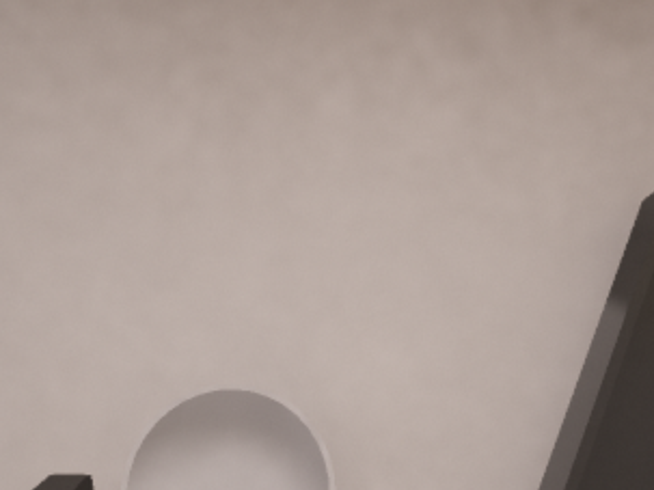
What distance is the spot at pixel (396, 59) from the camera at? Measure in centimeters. Approx. 38.3 cm.
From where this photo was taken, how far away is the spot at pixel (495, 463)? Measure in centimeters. Approx. 31.1 cm.
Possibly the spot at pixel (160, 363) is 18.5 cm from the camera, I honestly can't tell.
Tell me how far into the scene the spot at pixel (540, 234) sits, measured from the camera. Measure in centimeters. Approx. 34.5 cm.
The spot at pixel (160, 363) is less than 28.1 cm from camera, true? No.
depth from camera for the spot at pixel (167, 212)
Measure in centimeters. Approx. 36.6 cm.
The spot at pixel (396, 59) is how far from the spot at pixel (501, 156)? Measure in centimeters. Approx. 9.1 cm.
